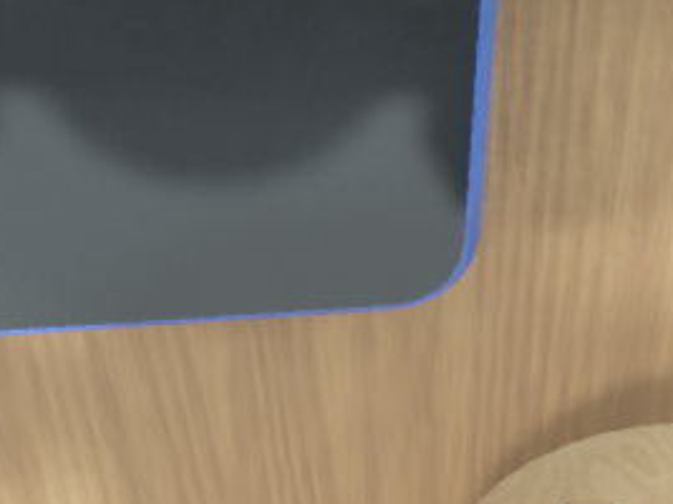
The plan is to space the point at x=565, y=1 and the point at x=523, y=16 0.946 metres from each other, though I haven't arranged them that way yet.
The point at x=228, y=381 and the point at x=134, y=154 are 0.041 metres apart.
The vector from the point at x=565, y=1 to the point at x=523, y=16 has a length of 0.005 metres.
